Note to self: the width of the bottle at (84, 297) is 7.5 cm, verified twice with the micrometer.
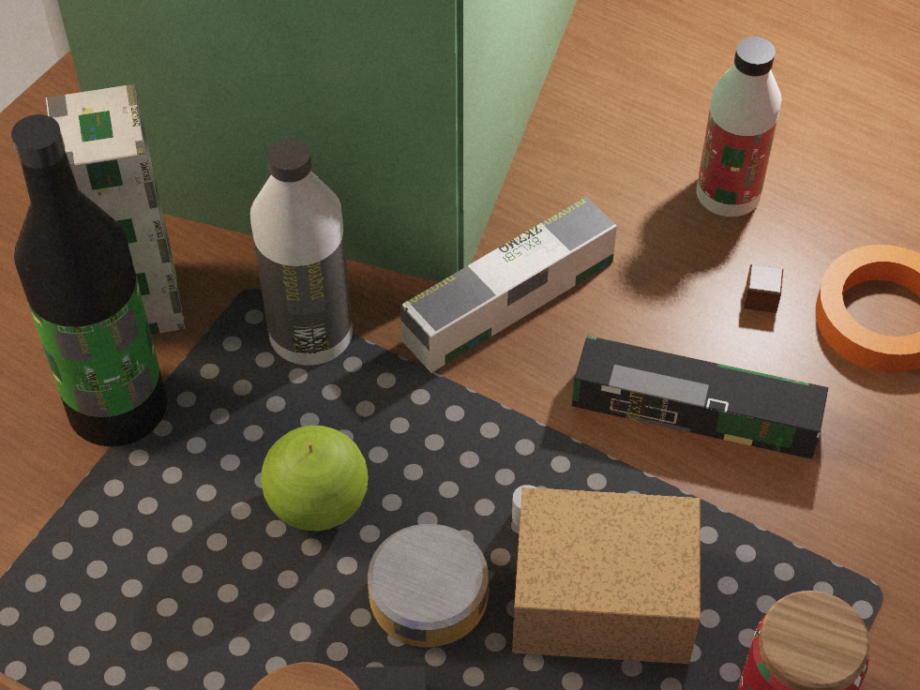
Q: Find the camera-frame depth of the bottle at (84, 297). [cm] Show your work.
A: Physical size = 7.5 cm, as given
Edges: (26, 297), (133, 261)
Size in pixels = sqrt((133 - 26)^2 + (297 - 261)^2) = 113 px
Focal length: about 1710 px
Distance = focal length * physical size / size in pixels = 1710 * 7.5 / 113 = 113.5 cm
